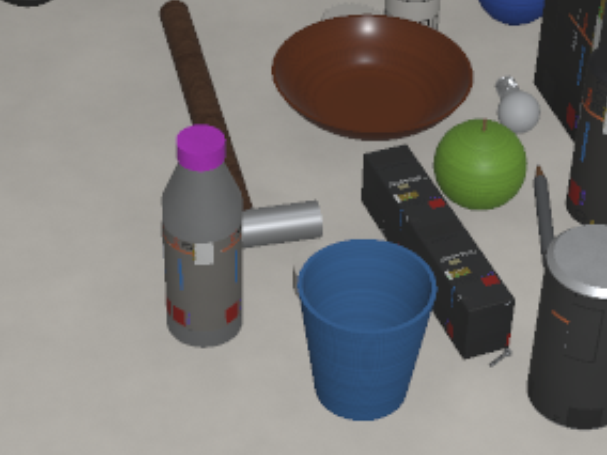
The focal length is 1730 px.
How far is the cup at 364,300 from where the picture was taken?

Roughly 111 cm

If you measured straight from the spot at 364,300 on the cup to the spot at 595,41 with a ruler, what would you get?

Roughly 28 cm

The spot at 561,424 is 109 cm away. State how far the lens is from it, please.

109 cm

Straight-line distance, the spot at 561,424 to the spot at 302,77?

Roughly 39 cm

